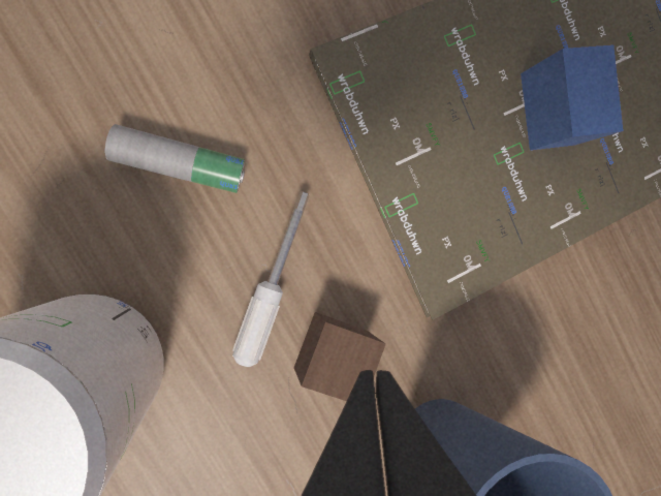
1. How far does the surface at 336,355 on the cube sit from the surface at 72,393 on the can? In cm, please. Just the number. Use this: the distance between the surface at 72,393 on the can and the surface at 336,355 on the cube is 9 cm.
9
